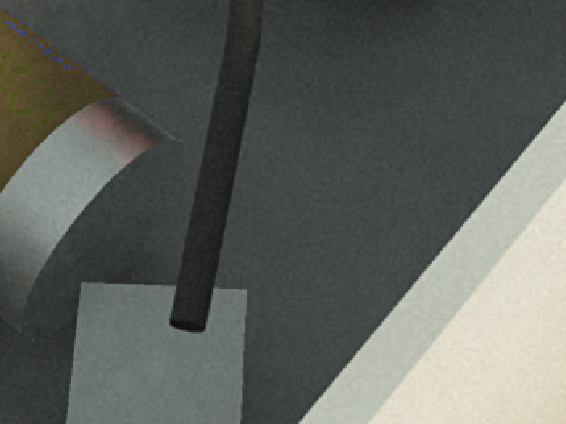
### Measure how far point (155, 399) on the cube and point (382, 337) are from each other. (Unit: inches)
5.9 in

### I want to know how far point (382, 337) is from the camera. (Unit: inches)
6.9 in

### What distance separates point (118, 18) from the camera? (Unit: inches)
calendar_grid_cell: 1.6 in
16 in

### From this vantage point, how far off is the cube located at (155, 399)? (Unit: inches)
12.5 in

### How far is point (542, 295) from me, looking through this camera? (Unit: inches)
8.5 in

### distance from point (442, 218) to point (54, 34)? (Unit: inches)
4.1 in

